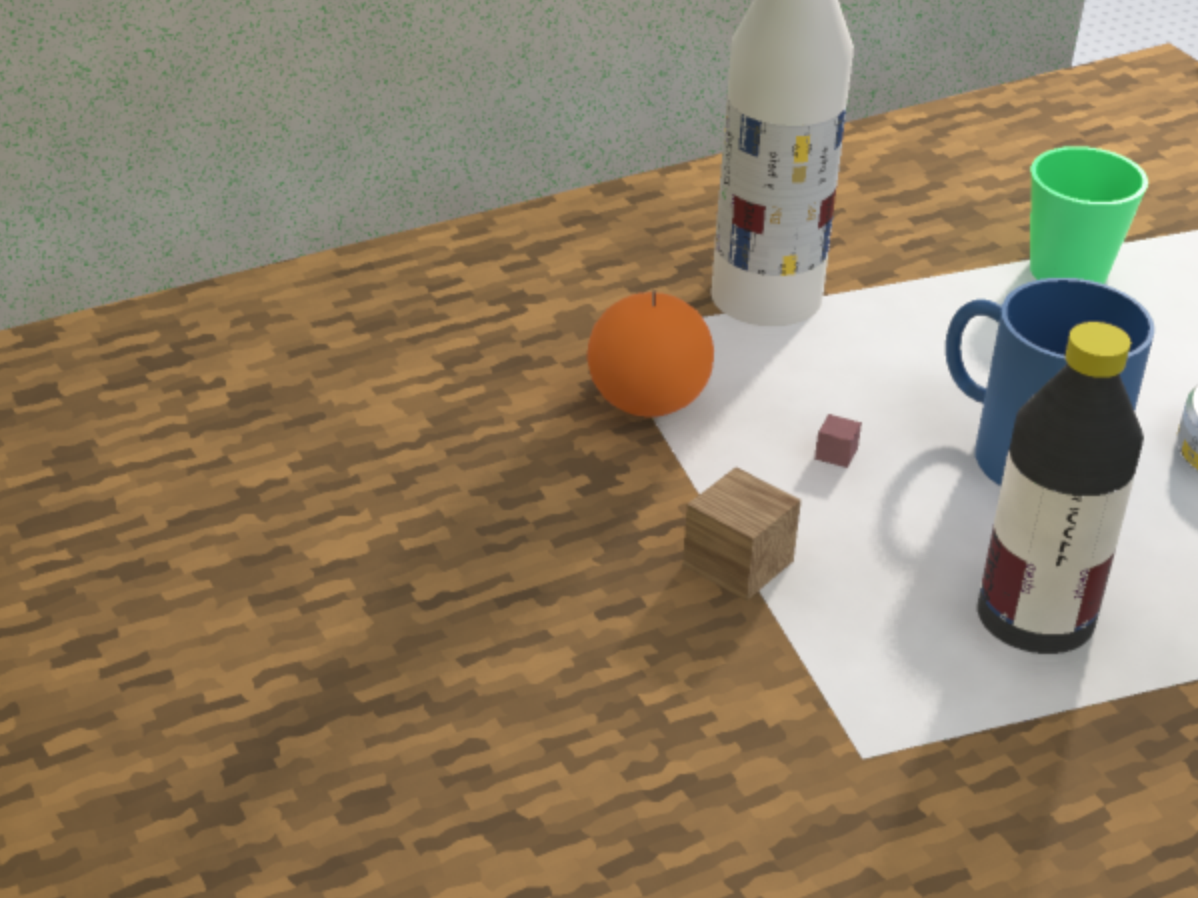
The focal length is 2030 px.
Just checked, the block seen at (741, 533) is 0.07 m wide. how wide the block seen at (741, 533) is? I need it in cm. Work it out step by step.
Actual size = 7.0 cm (given)
Answer: 7.0 cm
